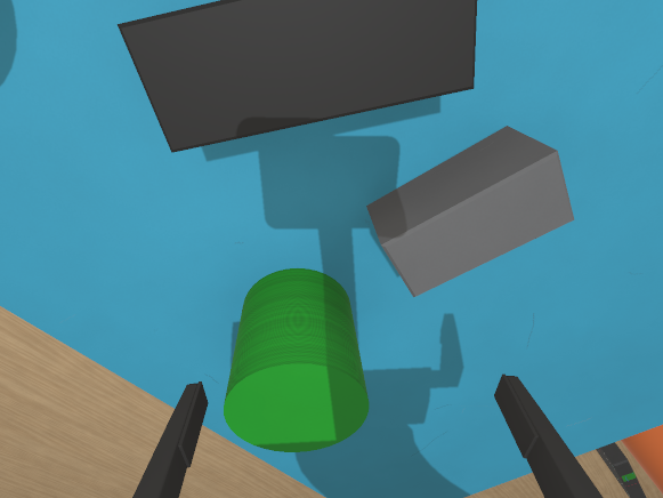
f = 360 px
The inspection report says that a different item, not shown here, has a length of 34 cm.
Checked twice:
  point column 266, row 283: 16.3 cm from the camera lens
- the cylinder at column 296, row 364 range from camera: 12.1 cm
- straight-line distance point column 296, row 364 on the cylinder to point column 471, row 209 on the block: 7.8 cm
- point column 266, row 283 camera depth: 16.3 cm
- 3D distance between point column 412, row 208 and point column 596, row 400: 21.9 cm
